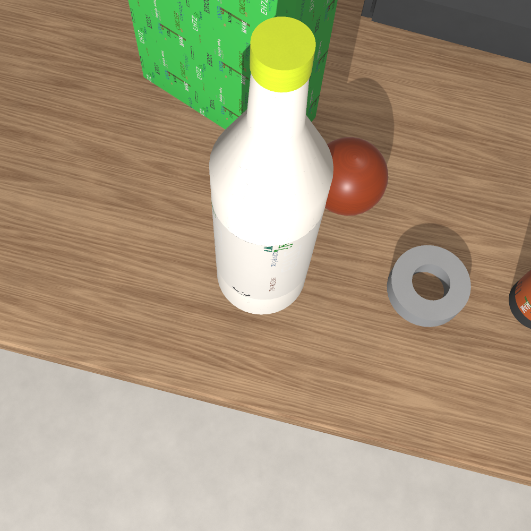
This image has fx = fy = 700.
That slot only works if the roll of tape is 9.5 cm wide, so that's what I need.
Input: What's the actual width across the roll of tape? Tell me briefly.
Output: Just about 6.9 cm.
